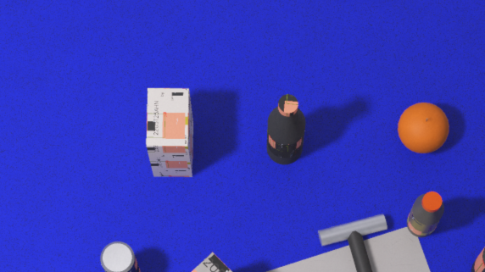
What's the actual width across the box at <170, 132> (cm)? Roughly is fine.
7 centimeters.
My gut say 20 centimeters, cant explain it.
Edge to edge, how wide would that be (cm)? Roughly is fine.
7 centimeters.
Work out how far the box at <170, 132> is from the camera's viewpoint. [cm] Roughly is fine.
221 centimeters.
